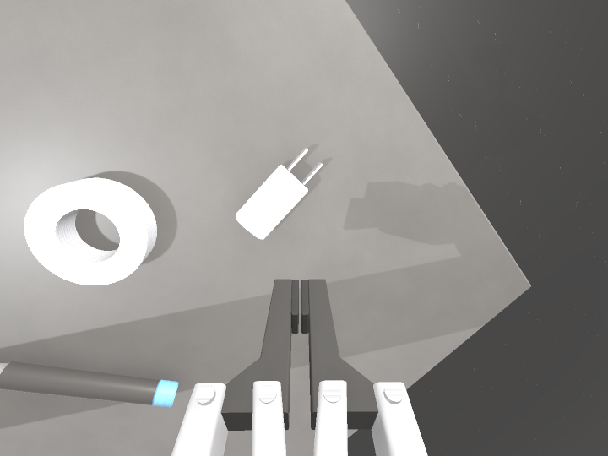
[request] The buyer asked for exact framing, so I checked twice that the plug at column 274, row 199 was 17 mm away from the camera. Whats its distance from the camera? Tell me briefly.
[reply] Roughly 17.2 cm. The 17 mm figure must have the wrong number or unit.
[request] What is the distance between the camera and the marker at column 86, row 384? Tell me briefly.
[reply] About 19.3 cm.
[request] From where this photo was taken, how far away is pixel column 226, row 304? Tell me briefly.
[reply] Maybe 20.9 cm.
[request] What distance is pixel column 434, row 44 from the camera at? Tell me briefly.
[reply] Approximately 99.6 cm.
